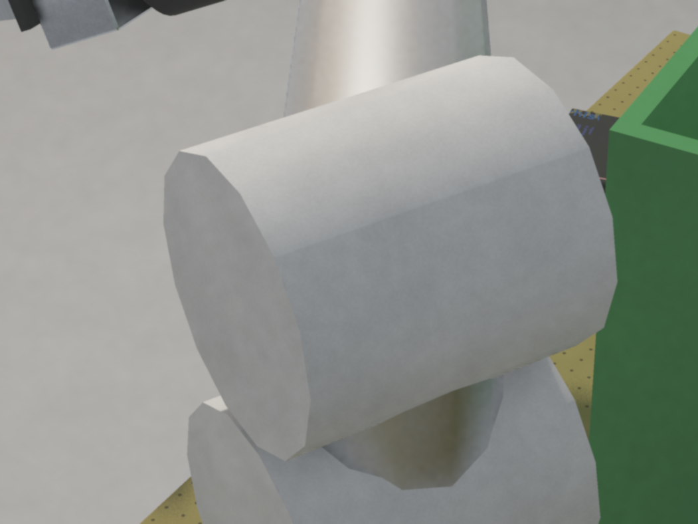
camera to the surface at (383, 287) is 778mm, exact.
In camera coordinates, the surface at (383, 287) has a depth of 778mm.
